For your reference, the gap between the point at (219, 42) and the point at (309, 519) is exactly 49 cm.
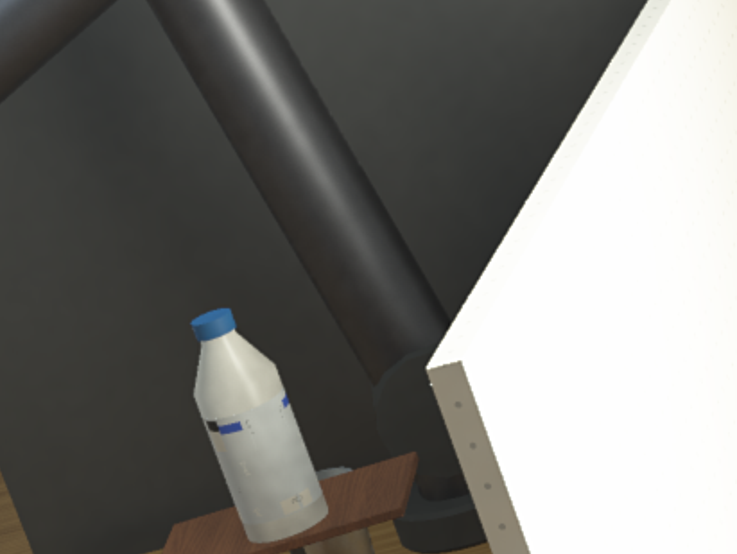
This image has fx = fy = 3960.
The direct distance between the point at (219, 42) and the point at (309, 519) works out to 49 cm.
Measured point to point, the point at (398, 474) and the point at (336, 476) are 8 cm apart.
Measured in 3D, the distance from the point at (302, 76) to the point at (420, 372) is 30 cm.
